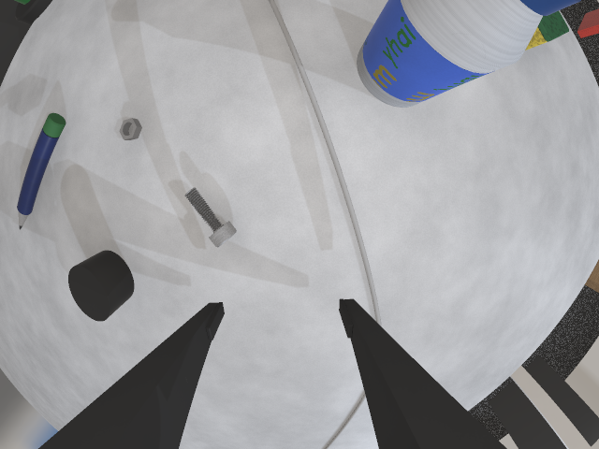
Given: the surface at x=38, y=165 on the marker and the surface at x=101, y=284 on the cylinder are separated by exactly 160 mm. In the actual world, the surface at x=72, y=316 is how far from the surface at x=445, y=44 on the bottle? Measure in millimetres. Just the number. 441
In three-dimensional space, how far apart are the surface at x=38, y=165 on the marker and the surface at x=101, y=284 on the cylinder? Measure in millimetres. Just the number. 160
